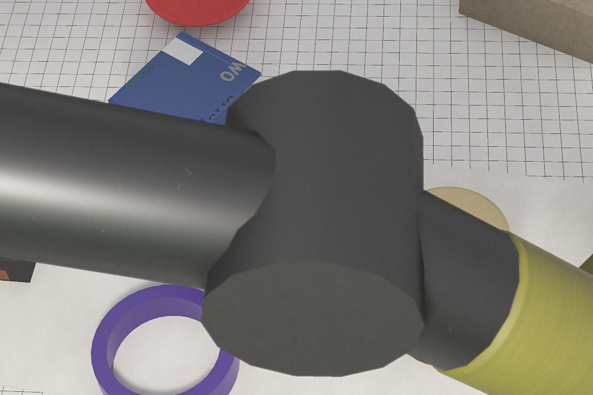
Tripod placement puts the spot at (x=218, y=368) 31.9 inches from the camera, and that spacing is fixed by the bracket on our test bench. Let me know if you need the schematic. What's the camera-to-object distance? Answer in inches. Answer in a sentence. The z-distance from the camera to the spot at (x=218, y=368) is 31.9 inches.
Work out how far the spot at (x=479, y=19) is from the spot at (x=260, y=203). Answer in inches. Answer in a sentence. The vector from the spot at (x=479, y=19) to the spot at (x=260, y=203) has a length of 25.6 inches.
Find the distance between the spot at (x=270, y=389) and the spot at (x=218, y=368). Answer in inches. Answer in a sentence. The 3D distance between the spot at (x=270, y=389) and the spot at (x=218, y=368) comes to 1.6 inches.
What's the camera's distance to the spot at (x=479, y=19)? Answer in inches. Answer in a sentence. Relative to the camera, the spot at (x=479, y=19) sits at a depth of 40.1 inches.
